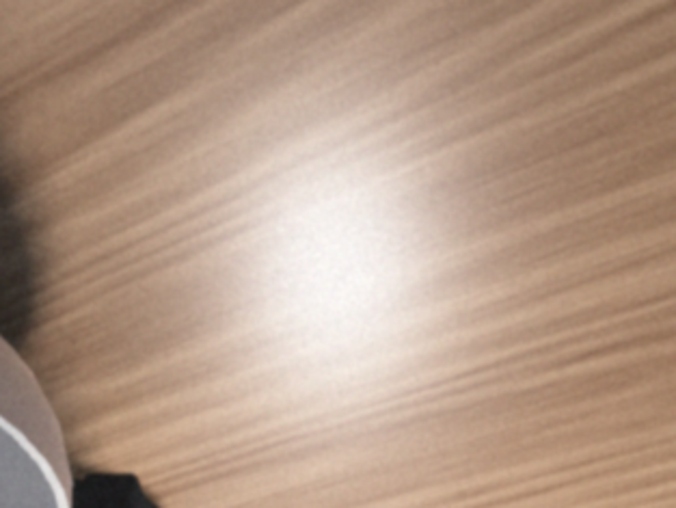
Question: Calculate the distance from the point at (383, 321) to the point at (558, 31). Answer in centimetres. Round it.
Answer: Looks like 13 cm.

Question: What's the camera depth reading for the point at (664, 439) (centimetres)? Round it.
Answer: 38 cm or so.

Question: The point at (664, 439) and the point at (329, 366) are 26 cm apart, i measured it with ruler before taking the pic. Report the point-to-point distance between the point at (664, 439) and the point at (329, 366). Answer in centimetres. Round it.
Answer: It comes to 26 cm.

